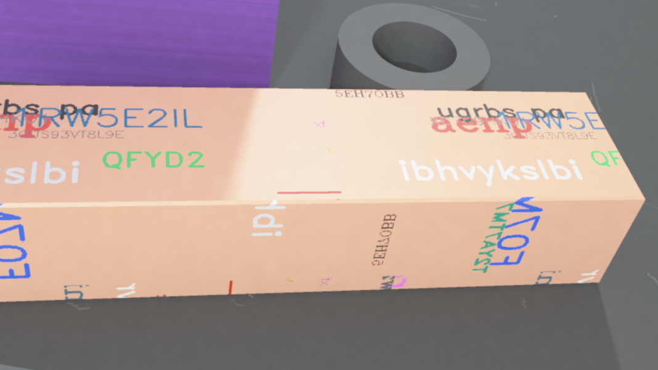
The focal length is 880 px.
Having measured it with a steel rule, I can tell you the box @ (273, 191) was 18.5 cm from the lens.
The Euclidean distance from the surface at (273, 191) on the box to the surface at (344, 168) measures 1.8 cm.
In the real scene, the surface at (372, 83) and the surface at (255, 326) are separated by 8.2 cm, point to point.
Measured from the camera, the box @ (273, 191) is 18.5 cm away.
